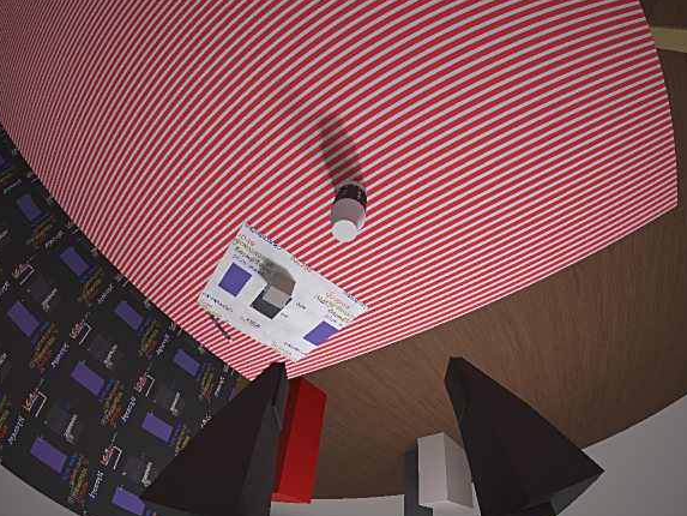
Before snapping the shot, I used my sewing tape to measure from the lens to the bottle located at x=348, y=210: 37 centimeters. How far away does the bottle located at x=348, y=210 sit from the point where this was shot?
37 centimeters

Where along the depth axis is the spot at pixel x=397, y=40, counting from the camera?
31.8 centimeters

